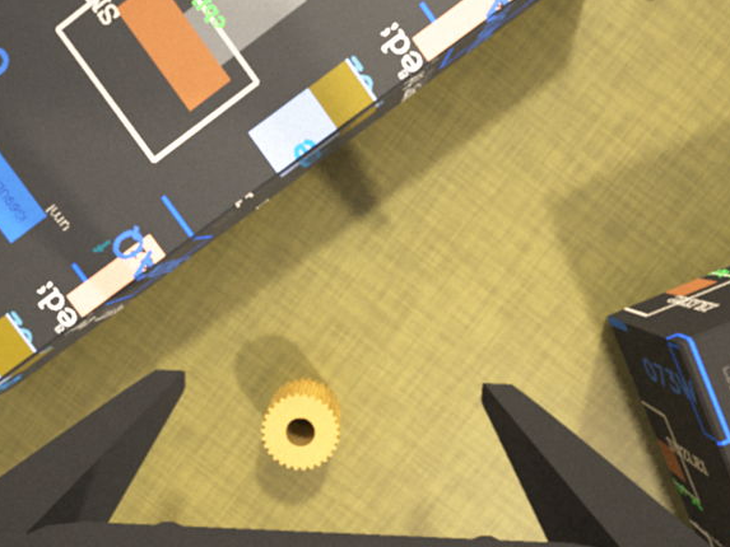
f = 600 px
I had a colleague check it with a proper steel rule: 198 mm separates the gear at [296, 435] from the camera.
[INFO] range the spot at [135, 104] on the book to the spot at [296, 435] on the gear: 114 mm
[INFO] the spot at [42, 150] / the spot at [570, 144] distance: 163 mm
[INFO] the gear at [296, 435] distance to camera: 198 mm
